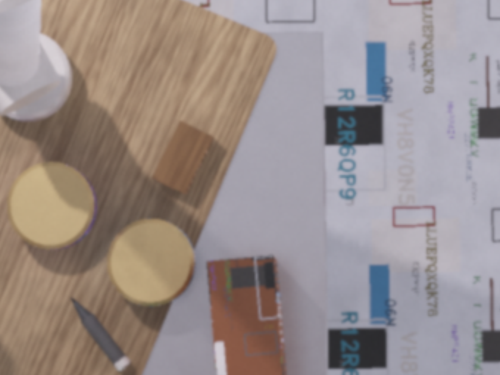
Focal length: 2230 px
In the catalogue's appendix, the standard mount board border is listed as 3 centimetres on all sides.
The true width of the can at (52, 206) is 9 centimetres.
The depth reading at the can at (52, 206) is 216 centimetres.
